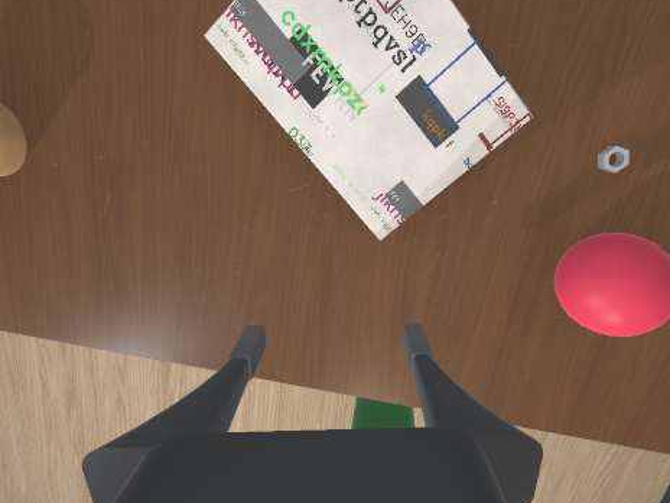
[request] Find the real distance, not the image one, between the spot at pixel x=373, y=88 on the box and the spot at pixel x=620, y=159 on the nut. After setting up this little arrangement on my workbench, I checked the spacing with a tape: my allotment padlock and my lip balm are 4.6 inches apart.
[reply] approx. 5.9 inches
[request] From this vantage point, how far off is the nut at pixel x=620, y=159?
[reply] approx. 6.8 inches
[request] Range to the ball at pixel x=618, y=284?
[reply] approx. 5.8 inches
